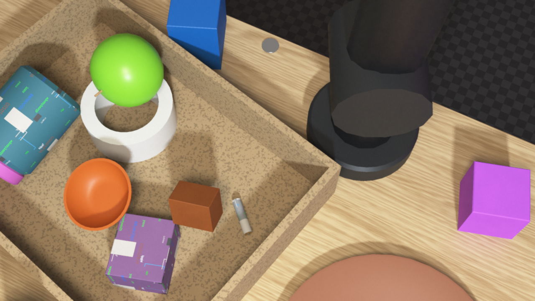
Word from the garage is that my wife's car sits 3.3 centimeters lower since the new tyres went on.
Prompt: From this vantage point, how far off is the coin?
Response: 89.3 centimeters

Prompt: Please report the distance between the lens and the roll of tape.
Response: 77.5 centimeters

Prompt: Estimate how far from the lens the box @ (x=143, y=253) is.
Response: 71.2 centimeters

